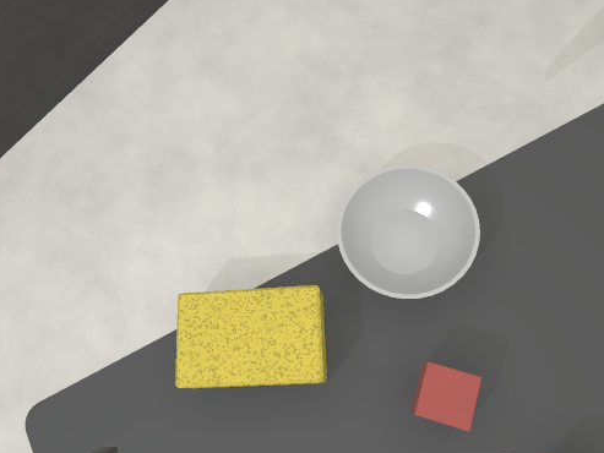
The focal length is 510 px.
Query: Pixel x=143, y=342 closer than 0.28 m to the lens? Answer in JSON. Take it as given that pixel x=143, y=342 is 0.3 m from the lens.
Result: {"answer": false}
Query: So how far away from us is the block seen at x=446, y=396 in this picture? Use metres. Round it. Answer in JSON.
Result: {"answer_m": 0.24}
